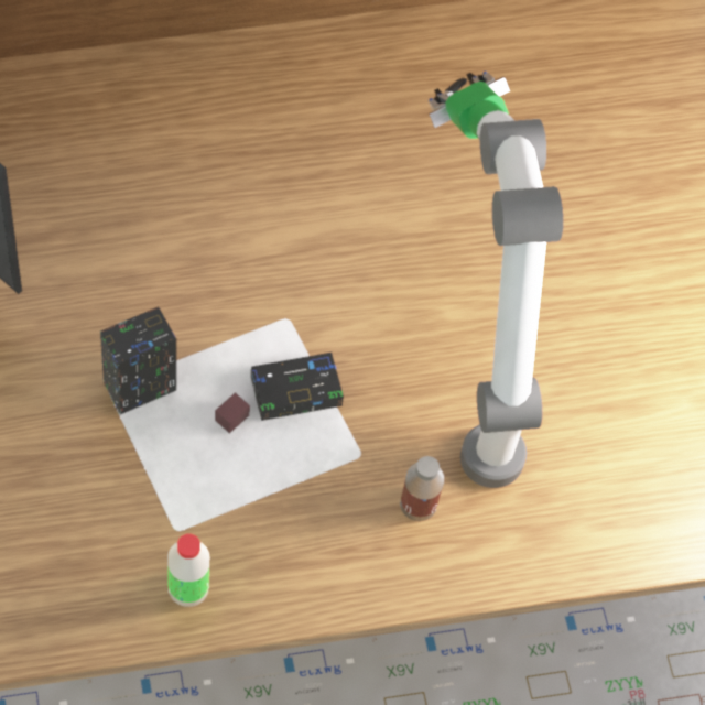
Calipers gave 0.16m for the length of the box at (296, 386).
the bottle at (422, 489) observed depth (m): 3.61
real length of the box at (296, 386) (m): 0.16
